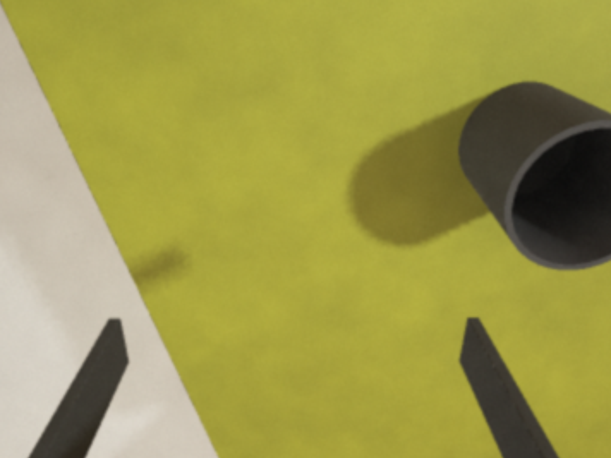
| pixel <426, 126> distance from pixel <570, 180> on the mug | 8.5 cm |
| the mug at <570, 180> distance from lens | 29.1 cm |
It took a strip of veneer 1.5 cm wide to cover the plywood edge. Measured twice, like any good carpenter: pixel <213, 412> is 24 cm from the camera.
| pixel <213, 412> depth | 24 cm |
